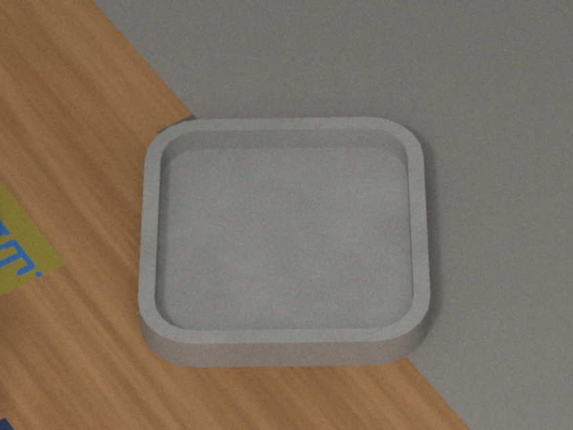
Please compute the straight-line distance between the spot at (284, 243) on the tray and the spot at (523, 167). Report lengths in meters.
Approximately 0.092 meters.

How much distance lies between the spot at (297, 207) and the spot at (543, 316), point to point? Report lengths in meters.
Roughly 0.095 meters in a straight line.

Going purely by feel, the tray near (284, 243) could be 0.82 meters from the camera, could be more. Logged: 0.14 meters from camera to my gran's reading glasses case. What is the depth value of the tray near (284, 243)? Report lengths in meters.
The depth is 0.863 meters.

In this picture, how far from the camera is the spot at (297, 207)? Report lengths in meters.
That's 0.874 meters.

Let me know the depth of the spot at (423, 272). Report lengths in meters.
The camera is 0.841 meters from the spot at (423, 272).

